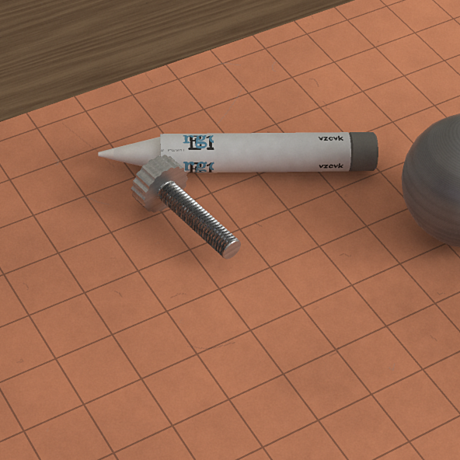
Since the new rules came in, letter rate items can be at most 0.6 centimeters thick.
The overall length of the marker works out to 12.4 centimeters.
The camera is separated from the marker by 58.3 centimeters.
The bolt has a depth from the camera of 56.1 centimeters.
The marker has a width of 1.7 centimeters.
